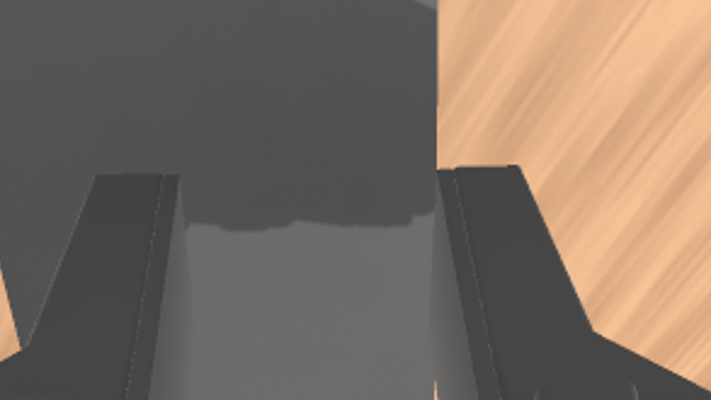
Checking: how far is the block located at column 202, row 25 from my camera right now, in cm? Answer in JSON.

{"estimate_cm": 11.2}

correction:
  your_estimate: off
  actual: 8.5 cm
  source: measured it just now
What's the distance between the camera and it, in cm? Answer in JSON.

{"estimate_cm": 8.5}

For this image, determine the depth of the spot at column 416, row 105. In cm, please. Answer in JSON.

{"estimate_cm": 9}

